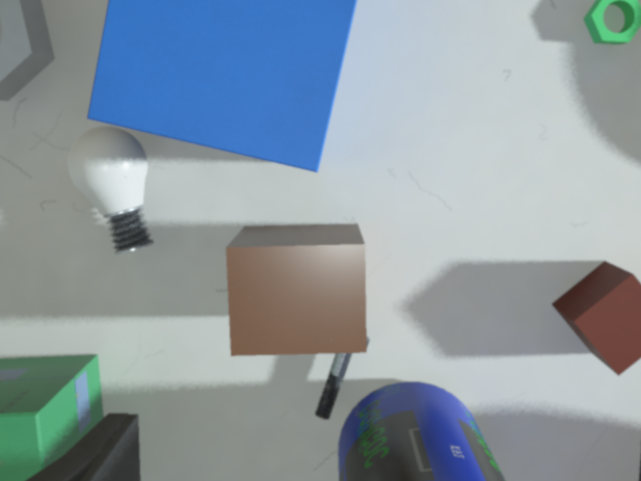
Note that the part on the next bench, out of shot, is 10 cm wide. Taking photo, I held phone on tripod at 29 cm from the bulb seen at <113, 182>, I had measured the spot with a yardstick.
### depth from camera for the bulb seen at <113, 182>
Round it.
29 cm from the camera.

